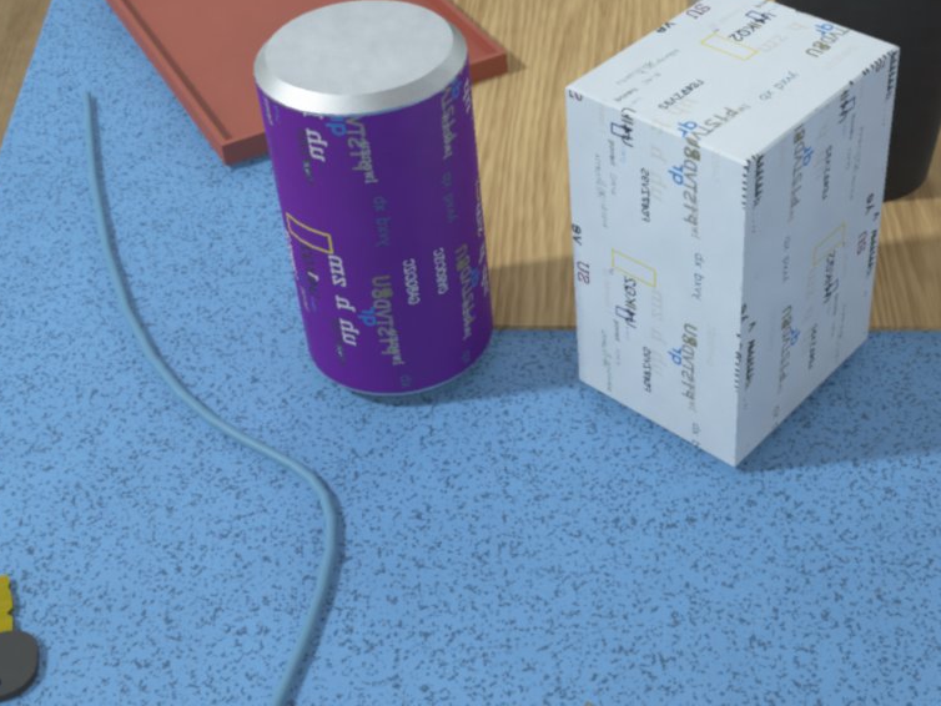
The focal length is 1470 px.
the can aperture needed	6 cm
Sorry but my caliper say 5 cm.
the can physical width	5 cm
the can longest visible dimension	10 cm
